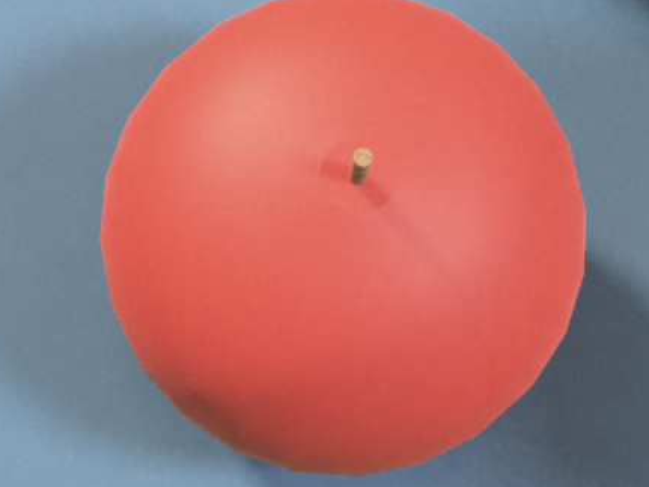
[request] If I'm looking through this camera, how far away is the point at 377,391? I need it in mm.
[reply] 265
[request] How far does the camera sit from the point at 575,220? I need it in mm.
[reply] 280
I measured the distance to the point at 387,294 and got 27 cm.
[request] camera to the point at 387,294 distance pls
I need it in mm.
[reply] 270
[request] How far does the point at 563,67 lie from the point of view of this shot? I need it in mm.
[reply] 350
